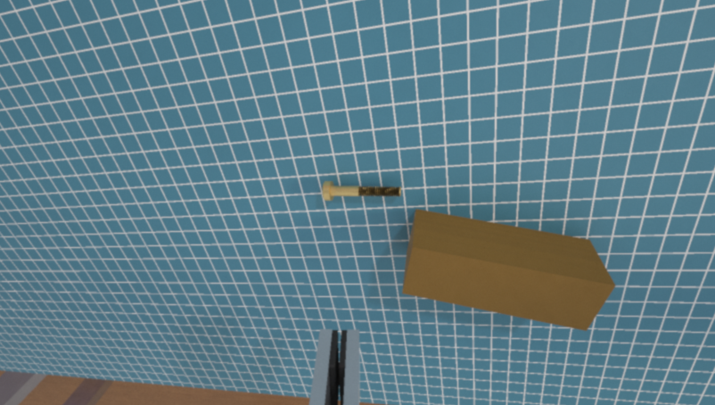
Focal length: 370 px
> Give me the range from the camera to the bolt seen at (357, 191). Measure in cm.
20.8
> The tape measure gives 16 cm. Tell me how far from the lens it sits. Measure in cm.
16
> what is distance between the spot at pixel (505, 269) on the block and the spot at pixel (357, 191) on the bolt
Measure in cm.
6.6
